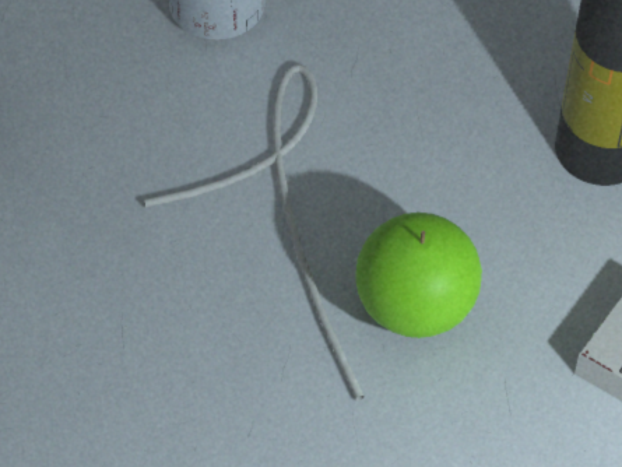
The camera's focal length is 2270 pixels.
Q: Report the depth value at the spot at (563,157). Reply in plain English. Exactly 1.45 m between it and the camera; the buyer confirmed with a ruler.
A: The camera sees the spot at (563,157) at a depth of 1.45 m.
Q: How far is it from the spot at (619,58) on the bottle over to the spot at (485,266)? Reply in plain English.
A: A string stretched from the spot at (619,58) on the bottle to the spot at (485,266) would measure 0.16 m.
